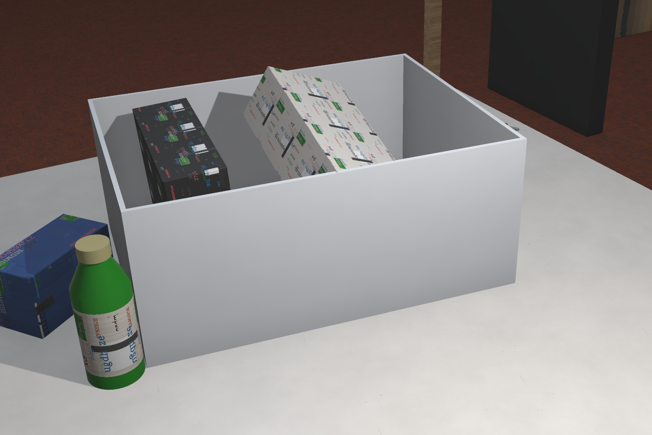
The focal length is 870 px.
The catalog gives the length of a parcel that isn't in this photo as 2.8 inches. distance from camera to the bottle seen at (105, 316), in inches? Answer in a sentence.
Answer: In camera coordinates, the bottle seen at (105, 316) has a depth of 30.4 inches.
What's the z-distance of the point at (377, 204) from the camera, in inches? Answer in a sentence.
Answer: The point at (377, 204) is at a depth of 33 inches.
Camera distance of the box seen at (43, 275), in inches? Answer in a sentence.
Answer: The depth at the box seen at (43, 275) is 34.1 inches.
